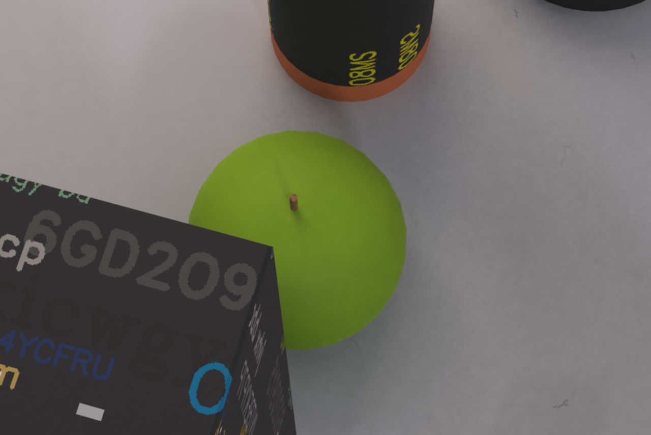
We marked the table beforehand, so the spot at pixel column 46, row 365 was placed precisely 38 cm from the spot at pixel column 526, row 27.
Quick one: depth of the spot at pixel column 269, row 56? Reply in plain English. Depth: 63.8 cm.
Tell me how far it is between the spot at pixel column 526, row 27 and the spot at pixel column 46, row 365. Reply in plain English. 38 cm
